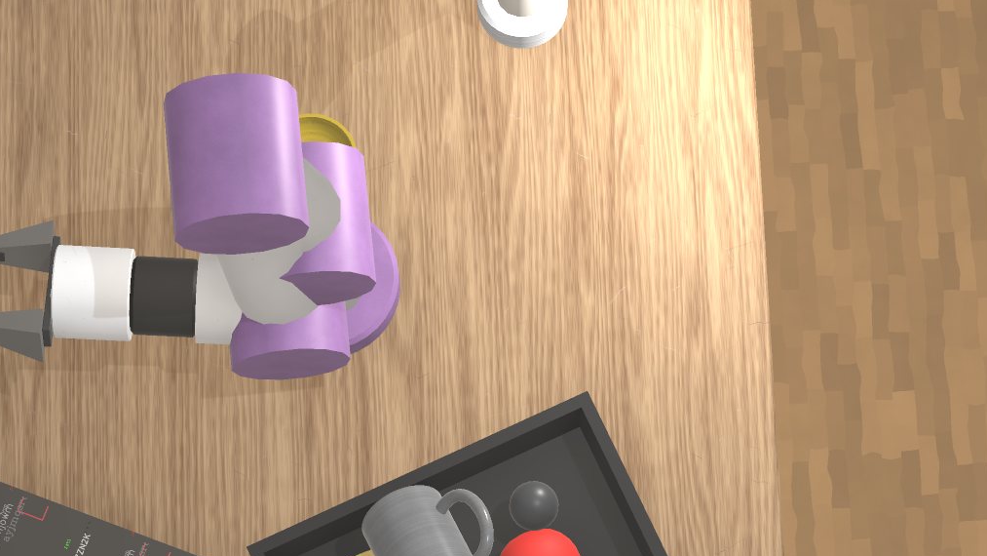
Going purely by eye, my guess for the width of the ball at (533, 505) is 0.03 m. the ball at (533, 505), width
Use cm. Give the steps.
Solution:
Depth ≈ 202.3 cm
Edges: (510, 505), (557, 505)
Span in the image = 557 - 510 = 47 px
Focal length ≈ 2540 px
Actual span = depth · span in the image / focal length = 202.3 · 47 / 2540 = 3.7 cm
